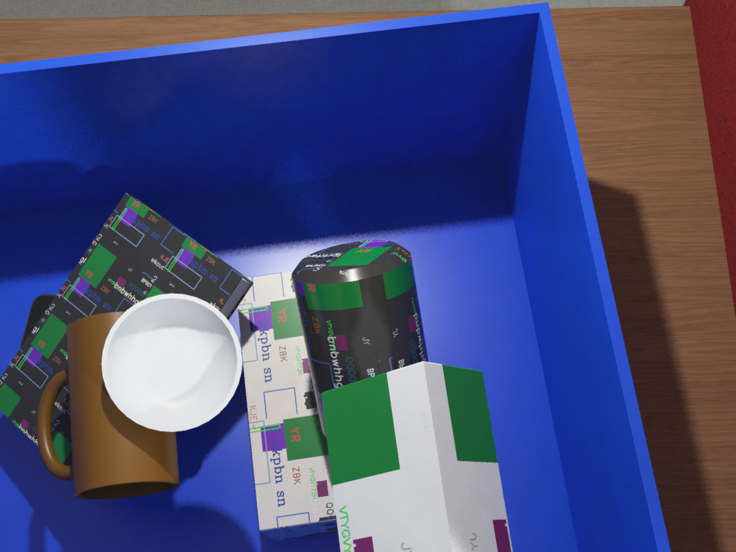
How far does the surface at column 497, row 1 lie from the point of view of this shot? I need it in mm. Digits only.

2023

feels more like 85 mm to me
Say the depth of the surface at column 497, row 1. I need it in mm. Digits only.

2023

